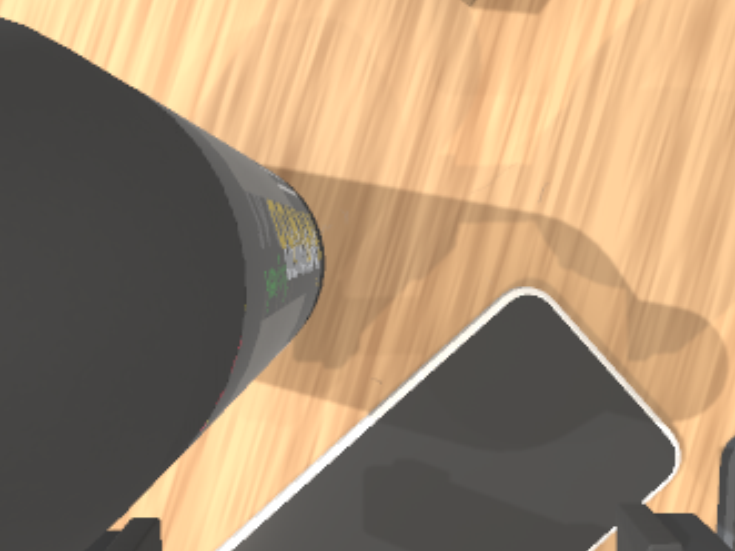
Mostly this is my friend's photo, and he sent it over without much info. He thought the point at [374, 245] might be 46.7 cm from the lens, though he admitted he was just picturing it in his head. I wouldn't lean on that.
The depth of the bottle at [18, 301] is 5.5 cm.
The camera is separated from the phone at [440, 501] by 21 cm.
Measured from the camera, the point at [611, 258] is 21.3 cm away.
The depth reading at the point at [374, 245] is 21.5 cm.
